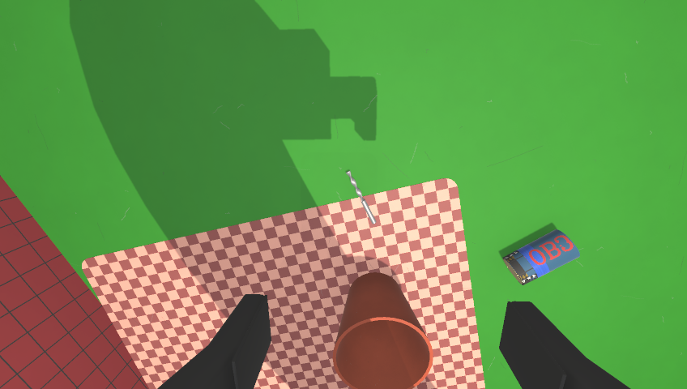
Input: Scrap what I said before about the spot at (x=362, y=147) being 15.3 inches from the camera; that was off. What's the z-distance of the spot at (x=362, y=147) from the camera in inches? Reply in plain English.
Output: In camera coordinates, the spot at (x=362, y=147) has a depth of 11.7 inches.
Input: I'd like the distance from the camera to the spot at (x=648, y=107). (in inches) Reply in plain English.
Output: In camera coordinates, the spot at (x=648, y=107) has a depth of 11 inches.
